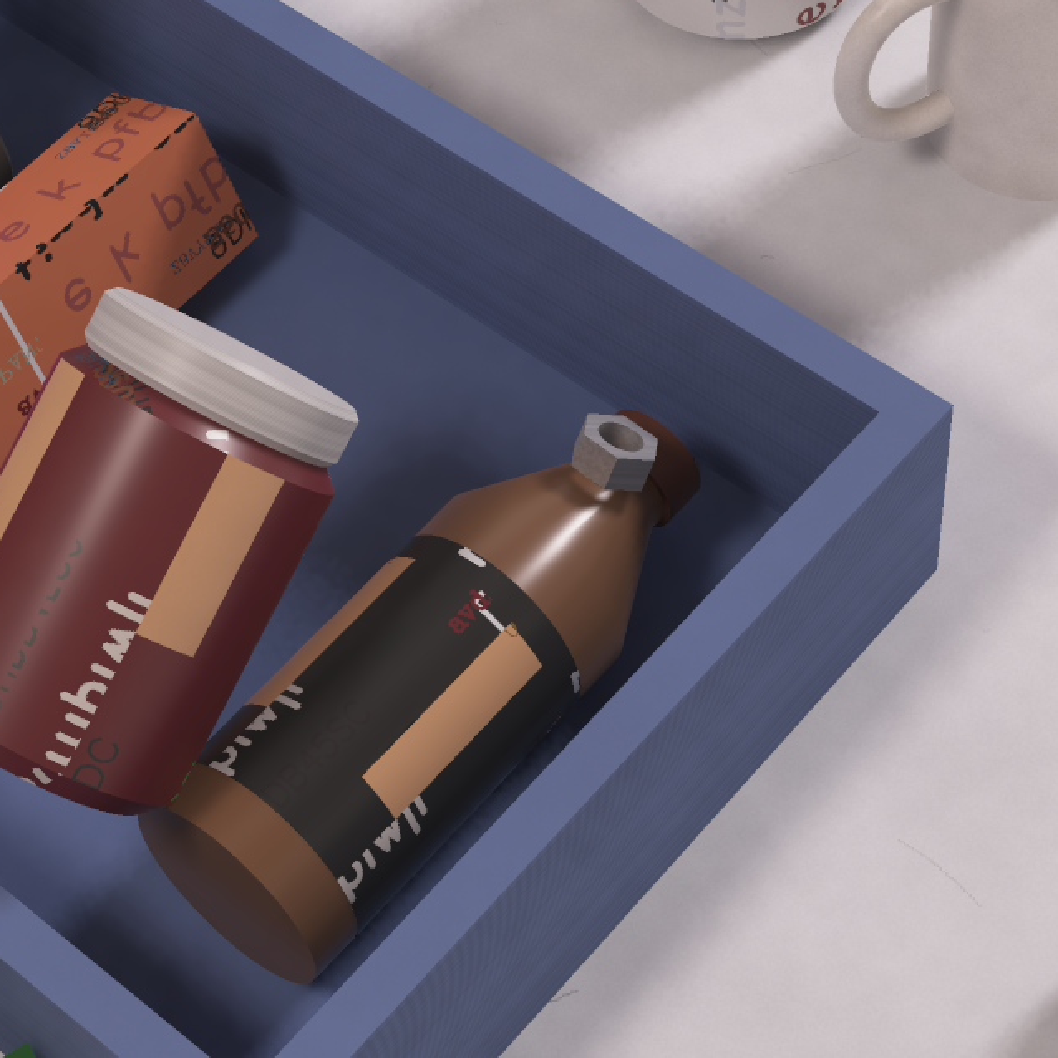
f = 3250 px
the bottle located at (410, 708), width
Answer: approximately 58mm
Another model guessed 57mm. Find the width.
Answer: approximately 58mm
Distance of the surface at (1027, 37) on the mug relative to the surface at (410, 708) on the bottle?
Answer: approximately 264mm
